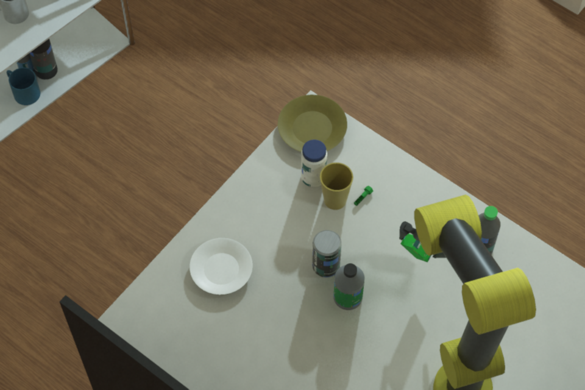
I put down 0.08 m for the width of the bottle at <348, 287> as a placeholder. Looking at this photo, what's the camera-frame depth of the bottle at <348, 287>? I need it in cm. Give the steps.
True size ~ 6.6 cm
Edges: (334, 285), (363, 287)
Apparent size = sqrt((363 - 334)**2 + (287 - 285)**2) = 29 px
Focal length ~ 1300 px
Distance = focal length * true size / apparent size = 1300 * 6.6 / 29 = 295.9 cm
